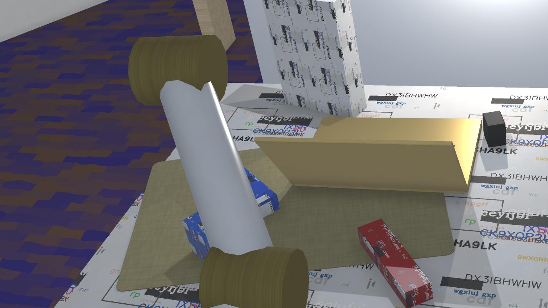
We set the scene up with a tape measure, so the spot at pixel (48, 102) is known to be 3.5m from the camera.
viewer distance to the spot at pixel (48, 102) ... 3.5m
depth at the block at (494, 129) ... 1.6m
